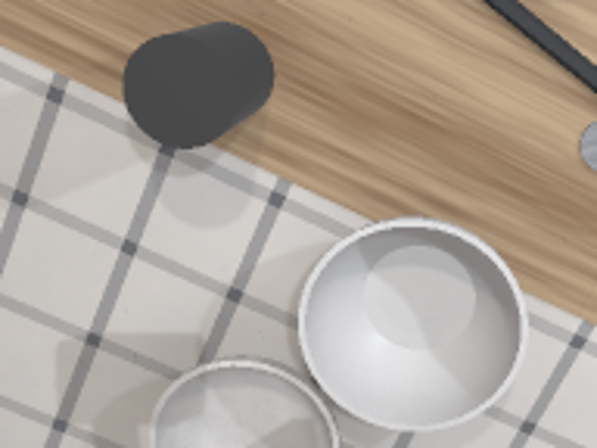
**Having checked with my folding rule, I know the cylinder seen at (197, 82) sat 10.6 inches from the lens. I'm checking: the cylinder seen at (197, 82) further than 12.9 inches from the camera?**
No

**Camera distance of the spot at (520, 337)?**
11.4 inches

